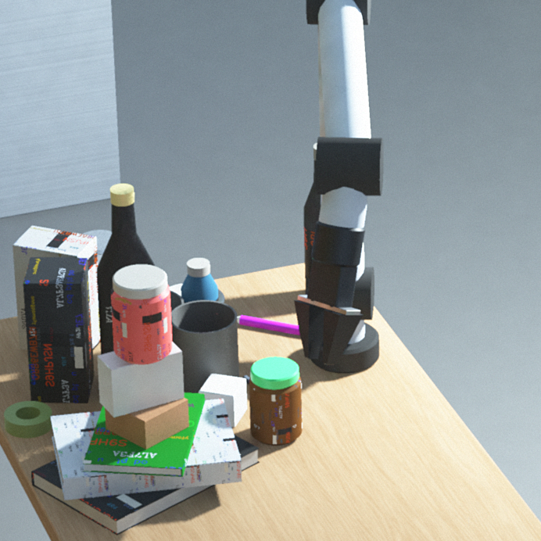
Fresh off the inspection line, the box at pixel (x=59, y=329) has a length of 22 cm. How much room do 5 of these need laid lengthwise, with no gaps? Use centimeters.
110 cm
